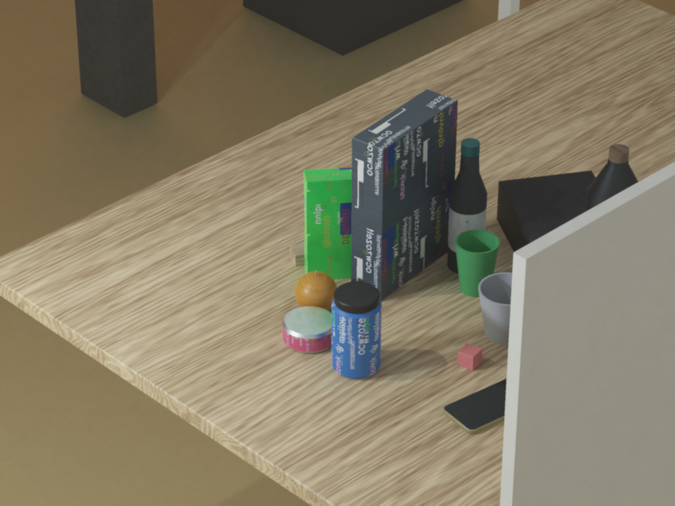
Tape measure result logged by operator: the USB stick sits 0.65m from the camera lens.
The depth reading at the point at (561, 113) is 4.12m.
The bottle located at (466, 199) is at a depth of 3.6m.
